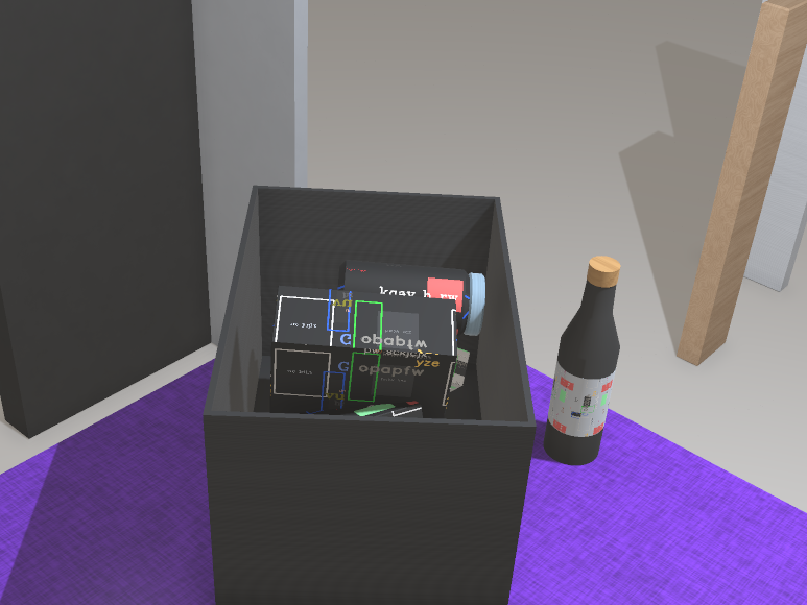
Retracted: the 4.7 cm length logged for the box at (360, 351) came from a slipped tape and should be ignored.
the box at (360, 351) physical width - 10.3 cm.
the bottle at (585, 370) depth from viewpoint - 111 cm.
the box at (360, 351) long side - 15.9 cm.
